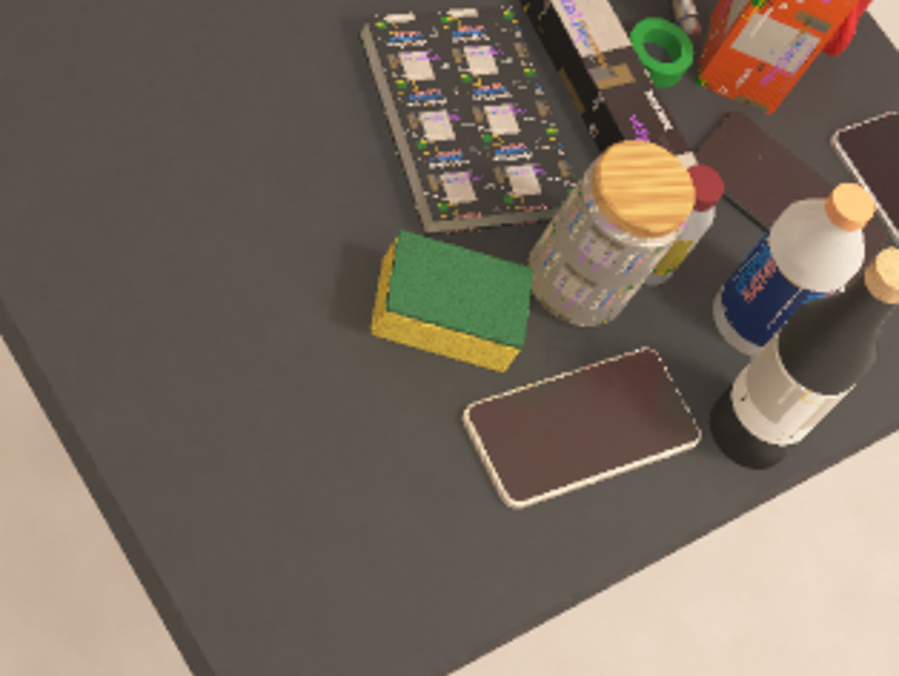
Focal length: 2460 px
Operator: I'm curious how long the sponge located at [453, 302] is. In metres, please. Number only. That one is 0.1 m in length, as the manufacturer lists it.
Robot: 0.1
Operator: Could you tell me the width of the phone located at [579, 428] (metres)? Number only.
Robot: 0.07
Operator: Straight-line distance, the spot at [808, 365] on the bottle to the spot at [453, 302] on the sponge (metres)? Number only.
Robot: 0.23
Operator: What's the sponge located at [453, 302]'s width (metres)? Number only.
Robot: 0.07
